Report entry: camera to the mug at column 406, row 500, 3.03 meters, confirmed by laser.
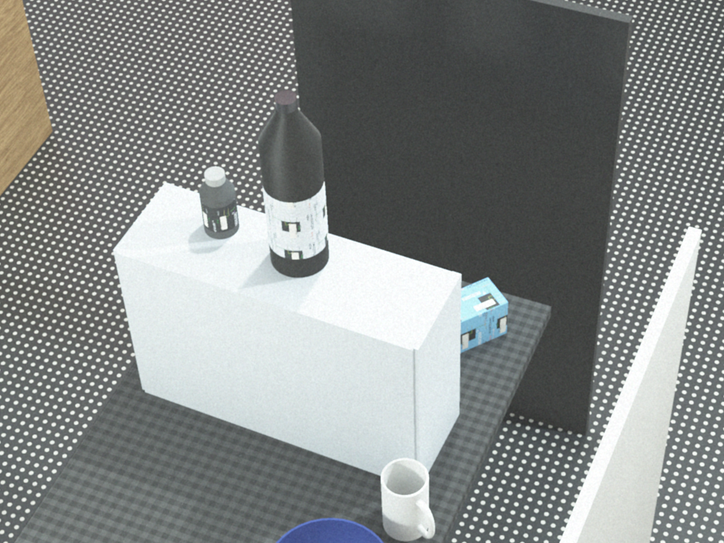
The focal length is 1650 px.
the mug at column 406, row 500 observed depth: 3.03 meters.
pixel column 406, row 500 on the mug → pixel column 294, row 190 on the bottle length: 0.62 meters.
